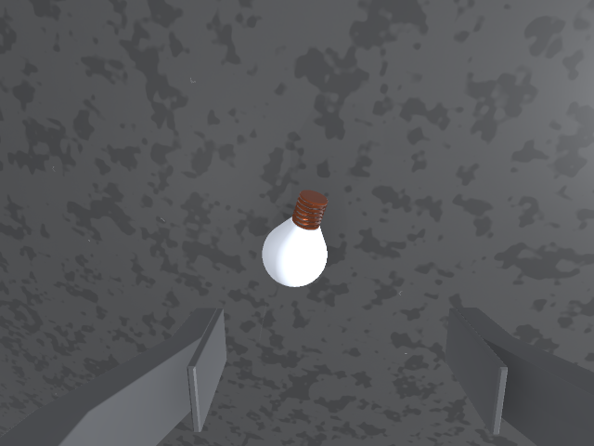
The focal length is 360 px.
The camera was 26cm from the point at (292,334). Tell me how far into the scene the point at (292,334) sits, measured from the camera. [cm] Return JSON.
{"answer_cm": 26}
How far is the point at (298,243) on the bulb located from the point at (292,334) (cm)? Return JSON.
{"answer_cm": 9.9}
